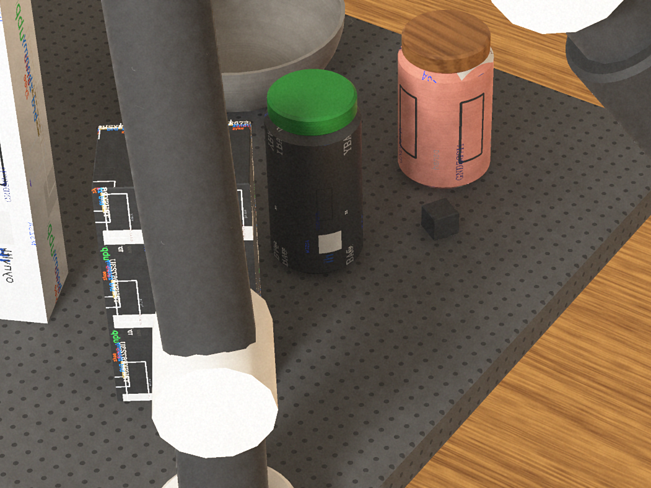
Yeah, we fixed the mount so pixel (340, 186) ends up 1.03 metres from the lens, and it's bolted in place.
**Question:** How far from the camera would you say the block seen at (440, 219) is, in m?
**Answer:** 1.08 metres

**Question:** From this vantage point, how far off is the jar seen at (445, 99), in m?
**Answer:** 1.08 metres

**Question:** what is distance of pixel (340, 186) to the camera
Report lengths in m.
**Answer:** 1.03 metres

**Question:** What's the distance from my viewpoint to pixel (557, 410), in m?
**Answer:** 1.98 metres

